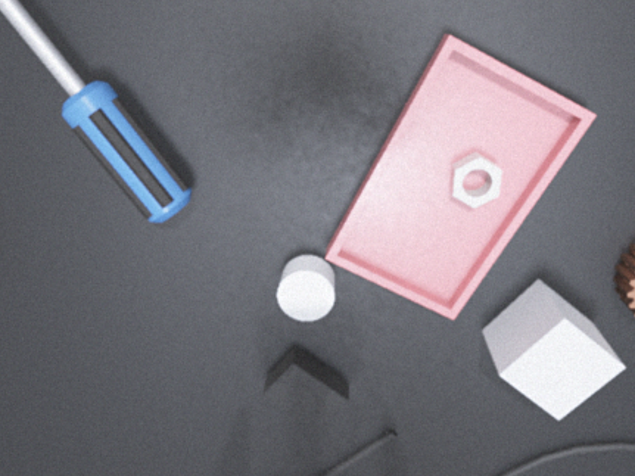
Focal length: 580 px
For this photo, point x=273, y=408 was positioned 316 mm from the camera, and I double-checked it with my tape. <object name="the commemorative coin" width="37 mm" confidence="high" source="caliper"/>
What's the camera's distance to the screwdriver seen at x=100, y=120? It's 236 mm away.
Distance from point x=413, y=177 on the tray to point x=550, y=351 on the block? It comes to 95 mm.
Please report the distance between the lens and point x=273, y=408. It's 316 mm.
